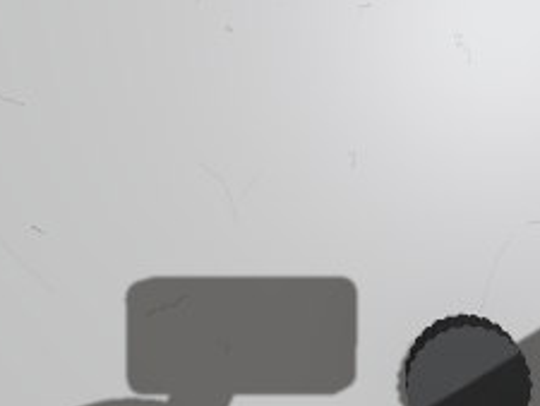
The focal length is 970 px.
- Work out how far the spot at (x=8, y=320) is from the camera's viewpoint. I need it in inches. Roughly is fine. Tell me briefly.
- 11 inches from the camera.
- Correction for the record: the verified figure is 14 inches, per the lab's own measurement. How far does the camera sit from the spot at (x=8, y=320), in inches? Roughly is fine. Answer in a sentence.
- That's 14 inches.
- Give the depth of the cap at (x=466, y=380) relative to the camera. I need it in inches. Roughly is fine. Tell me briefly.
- 12 inches.
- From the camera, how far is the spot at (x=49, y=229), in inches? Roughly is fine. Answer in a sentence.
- The depth is 14 inches.
